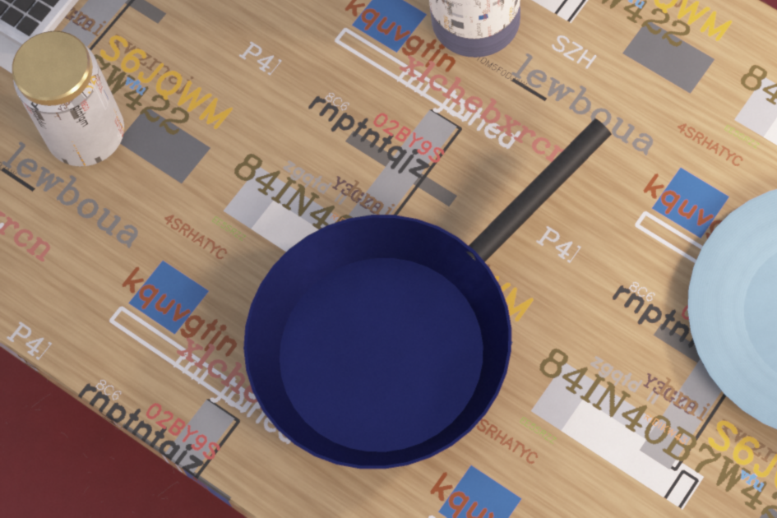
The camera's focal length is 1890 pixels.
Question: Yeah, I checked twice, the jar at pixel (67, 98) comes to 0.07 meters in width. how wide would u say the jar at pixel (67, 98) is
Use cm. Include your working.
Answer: Actual size ≈ 7.0 cm (given)
No estimate is needed, so the answer is 7.0 cm.
